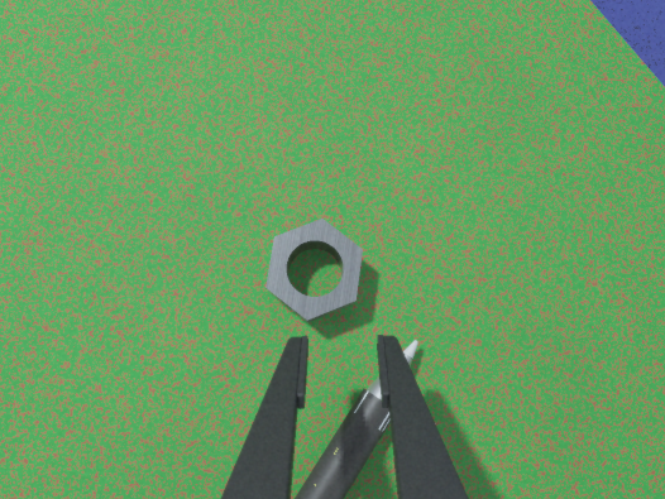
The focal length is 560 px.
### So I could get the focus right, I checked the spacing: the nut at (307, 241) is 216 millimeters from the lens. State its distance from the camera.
216 millimeters.

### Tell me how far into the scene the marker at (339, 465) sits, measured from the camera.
About 204 millimeters.

